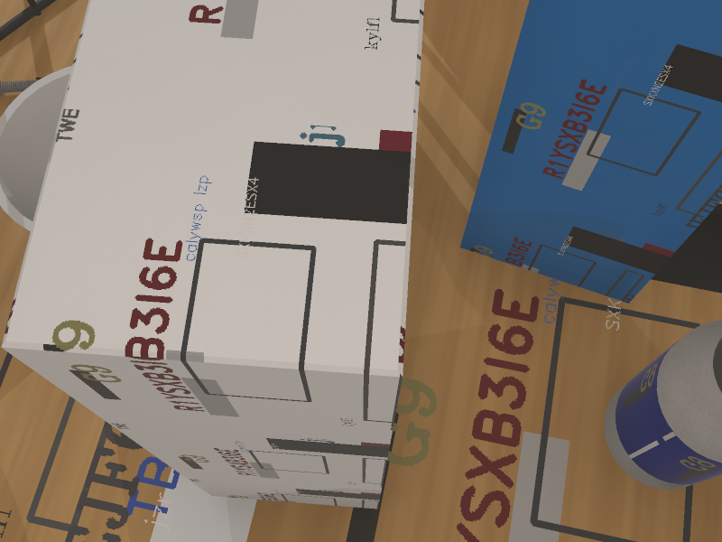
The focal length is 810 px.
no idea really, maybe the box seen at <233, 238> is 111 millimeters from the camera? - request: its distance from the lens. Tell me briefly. That's 130 millimeters.
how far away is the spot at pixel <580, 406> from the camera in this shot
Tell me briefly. 313 millimeters from the camera.
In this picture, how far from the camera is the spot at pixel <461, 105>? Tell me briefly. 364 millimeters.
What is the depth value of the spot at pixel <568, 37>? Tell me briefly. I'd estimate 205 millimeters.
